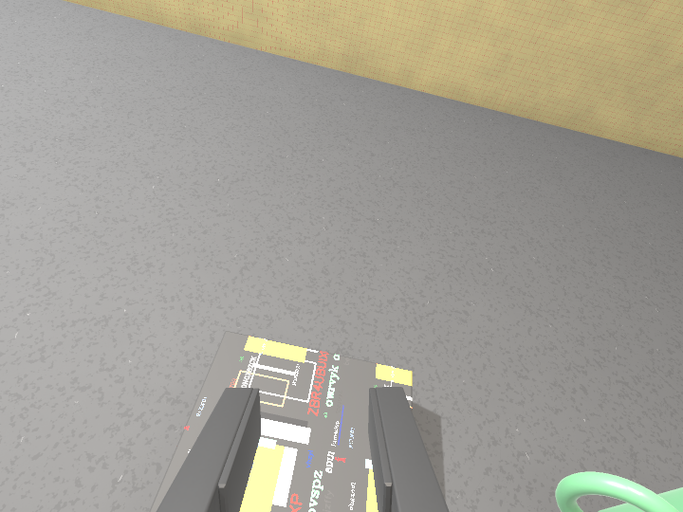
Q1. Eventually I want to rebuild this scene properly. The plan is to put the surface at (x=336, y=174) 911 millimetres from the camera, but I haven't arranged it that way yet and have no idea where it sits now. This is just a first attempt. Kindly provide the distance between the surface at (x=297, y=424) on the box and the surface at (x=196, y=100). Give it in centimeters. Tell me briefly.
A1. The distance is about 46.1 cm.

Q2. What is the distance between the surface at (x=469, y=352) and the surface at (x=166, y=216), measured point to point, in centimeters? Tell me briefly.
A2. About 29.2 cm apart.

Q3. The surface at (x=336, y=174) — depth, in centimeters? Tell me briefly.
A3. Its depth is about 43.7 cm.

